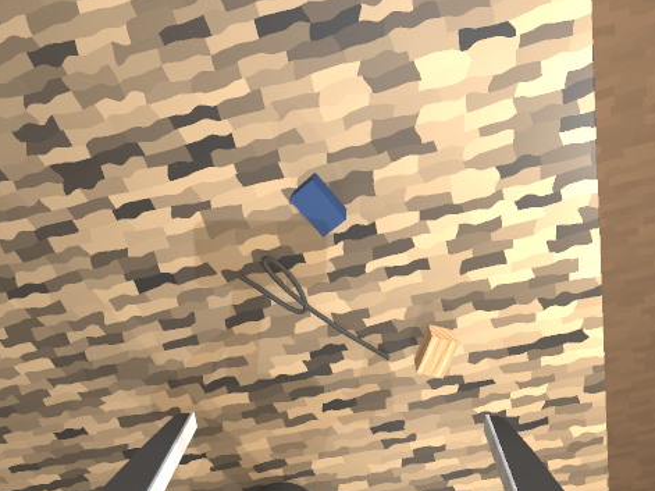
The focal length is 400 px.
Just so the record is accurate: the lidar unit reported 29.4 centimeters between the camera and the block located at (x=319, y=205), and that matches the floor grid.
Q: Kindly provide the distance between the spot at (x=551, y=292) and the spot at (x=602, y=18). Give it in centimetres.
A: 90.7
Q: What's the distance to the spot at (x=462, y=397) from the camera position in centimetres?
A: 38.9
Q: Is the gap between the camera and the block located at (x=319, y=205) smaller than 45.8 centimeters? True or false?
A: True
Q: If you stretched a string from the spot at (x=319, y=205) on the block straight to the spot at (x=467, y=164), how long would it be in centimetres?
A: 12
